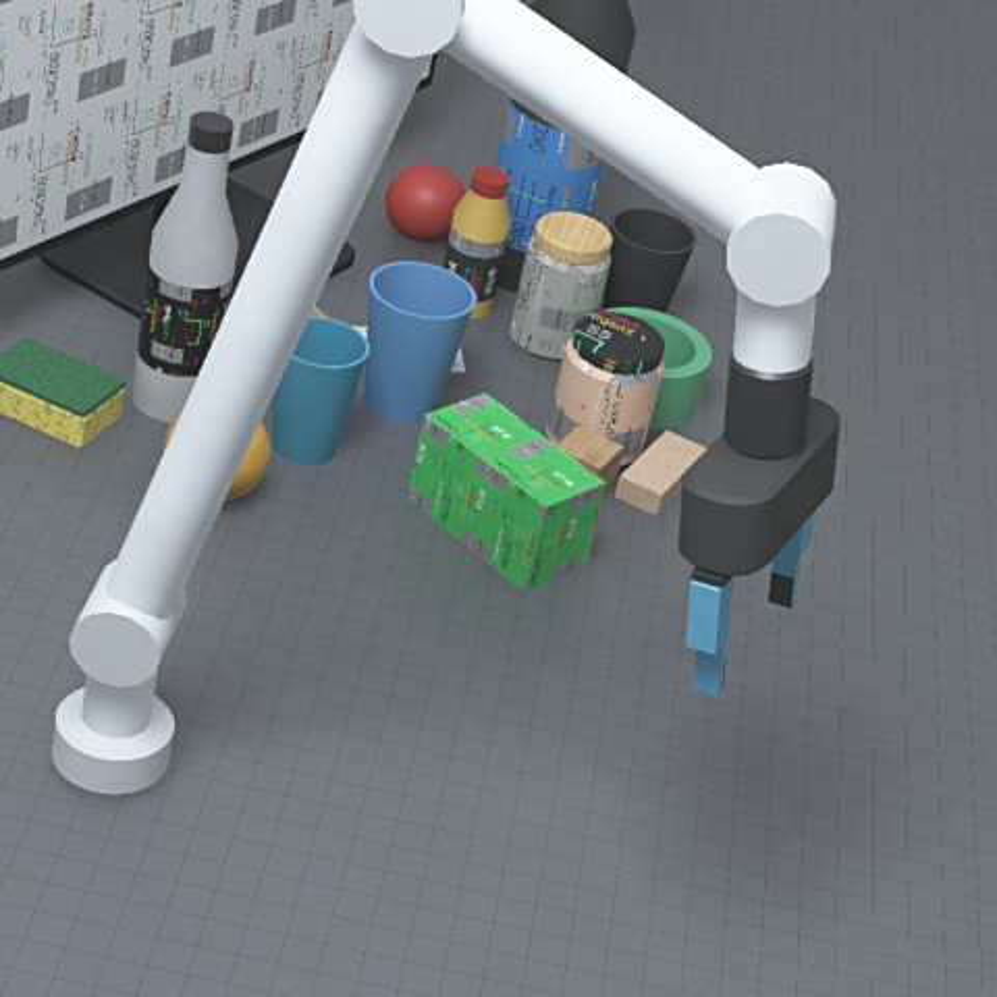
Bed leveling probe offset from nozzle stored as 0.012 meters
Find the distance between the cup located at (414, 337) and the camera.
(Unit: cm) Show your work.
Physical size ≈ 6.7 cm
Opposite edges: (368, 340), (460, 345)
Size in the image = √((460 - 368)² + (345 - 340)²) = 92 px
Focal length ≈ 2510 px
Depth = focal length × physical size / size in the image = 2510 × 6.7 / 92 = 182.8 cm
